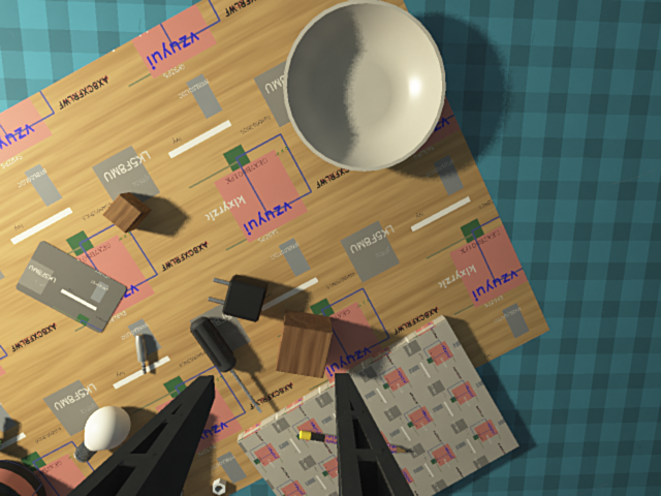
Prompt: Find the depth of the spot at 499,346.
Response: 44.4 centimetres

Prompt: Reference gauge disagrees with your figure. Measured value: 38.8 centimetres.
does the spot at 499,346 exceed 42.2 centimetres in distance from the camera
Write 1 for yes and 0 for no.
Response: 0

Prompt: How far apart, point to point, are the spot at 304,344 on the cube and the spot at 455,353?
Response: 13.6 centimetres

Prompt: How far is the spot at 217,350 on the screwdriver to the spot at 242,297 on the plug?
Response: 5.3 centimetres

